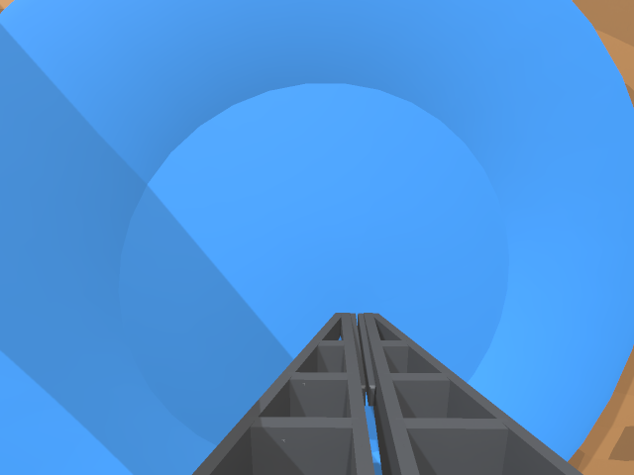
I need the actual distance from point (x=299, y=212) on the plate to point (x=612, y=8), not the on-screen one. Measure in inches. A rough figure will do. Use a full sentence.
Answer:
Between point (x=299, y=212) on the plate and point (x=612, y=8), the distance is 5in.
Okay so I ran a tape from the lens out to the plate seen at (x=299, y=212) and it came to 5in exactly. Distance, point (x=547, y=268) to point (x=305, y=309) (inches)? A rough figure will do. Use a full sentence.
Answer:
The direct distance between point (x=547, y=268) and point (x=305, y=309) works out to 3in.
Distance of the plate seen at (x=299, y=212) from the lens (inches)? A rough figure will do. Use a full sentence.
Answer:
The depth of the plate seen at (x=299, y=212) is 5in.
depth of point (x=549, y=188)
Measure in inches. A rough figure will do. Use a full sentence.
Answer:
The distance between the lens and point (x=549, y=188) is 5in.
